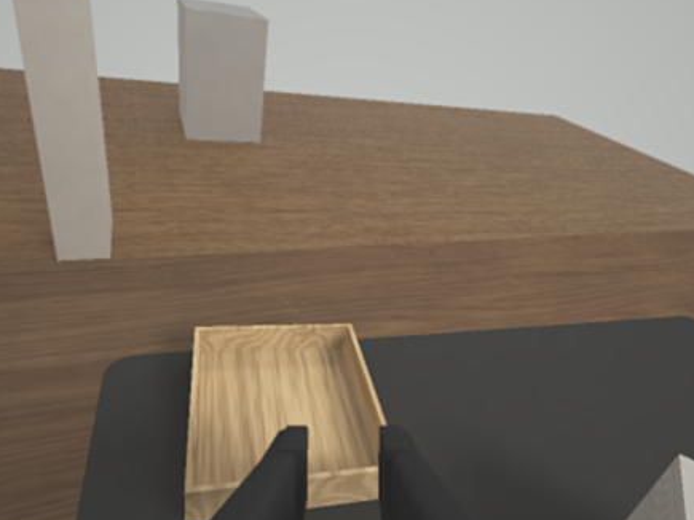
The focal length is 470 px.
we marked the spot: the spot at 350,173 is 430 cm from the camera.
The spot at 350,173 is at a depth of 430 cm.
